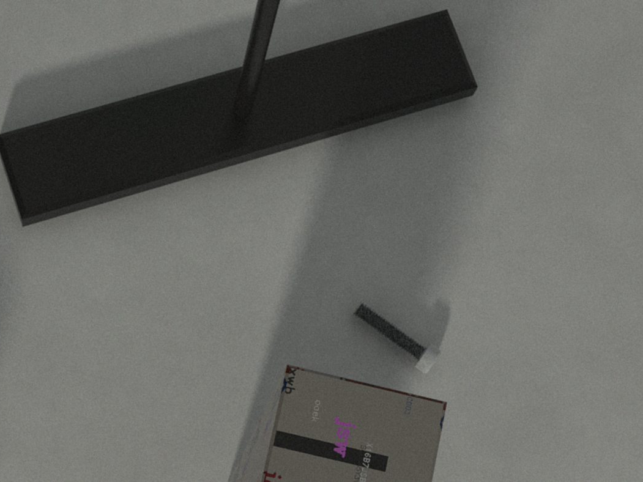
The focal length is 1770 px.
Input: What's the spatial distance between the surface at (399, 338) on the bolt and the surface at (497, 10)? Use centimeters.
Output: 12.8 cm
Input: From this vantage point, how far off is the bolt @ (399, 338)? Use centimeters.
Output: 57.7 cm
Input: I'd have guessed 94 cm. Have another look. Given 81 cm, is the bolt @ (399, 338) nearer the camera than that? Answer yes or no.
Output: yes
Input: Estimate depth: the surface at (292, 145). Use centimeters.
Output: 59.4 cm
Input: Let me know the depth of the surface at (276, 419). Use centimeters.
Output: 39.3 cm
